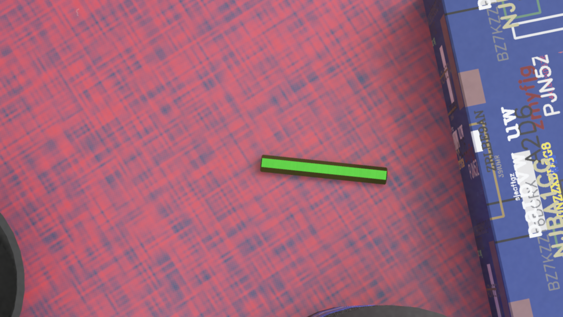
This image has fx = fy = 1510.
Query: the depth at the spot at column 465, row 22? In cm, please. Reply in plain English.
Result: 63.6 cm, roughly.
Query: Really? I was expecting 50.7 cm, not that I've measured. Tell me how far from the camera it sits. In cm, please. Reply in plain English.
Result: Looks like 63.6 cm.
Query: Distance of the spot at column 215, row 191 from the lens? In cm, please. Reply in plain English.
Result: Somewhere near 68.7 cm.
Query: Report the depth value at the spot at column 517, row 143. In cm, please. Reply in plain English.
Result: I'd estimate 63.1 cm.
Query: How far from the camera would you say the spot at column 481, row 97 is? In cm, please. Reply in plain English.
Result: Approximately 63.3 cm.
